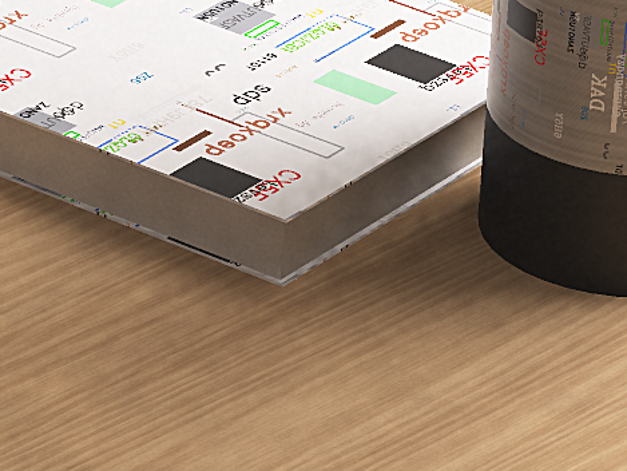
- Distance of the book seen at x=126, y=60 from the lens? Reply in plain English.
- 1.7 metres, roughly.
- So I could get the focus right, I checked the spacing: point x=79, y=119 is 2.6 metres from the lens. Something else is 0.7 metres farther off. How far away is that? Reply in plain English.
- That comes to 3.3 metres.
